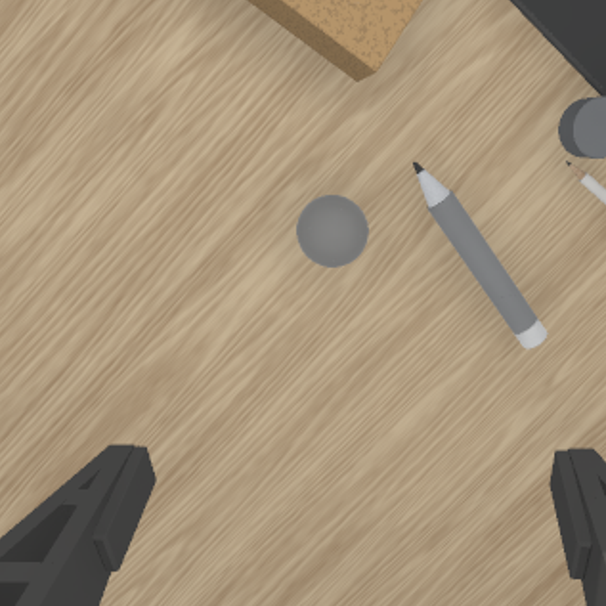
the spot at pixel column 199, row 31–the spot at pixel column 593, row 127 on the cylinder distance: 236 mm.
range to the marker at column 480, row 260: 424 mm.
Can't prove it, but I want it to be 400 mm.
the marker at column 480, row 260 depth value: 424 mm.
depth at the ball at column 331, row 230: 391 mm.
